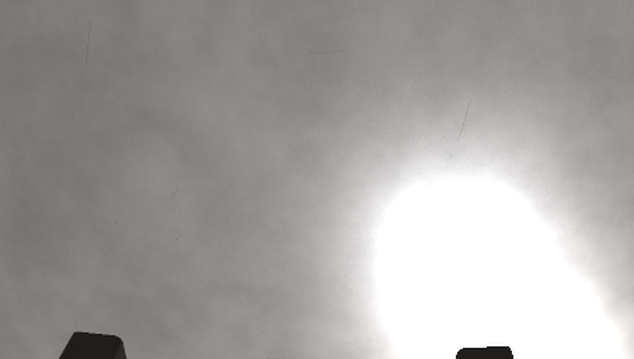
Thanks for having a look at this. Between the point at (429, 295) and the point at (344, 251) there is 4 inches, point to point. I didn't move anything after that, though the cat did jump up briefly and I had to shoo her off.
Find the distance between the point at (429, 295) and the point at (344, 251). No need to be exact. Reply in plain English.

Straight line: 4 inches.

